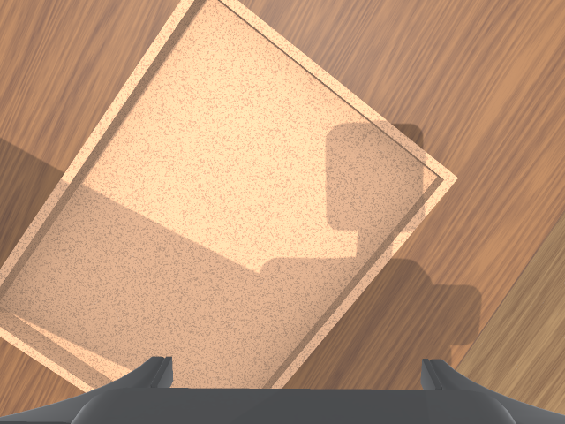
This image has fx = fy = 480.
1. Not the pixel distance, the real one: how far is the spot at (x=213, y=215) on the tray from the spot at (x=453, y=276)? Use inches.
~5 inches
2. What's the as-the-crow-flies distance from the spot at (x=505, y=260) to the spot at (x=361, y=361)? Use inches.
~4 inches
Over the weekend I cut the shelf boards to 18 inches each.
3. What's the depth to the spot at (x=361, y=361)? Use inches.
~11 inches
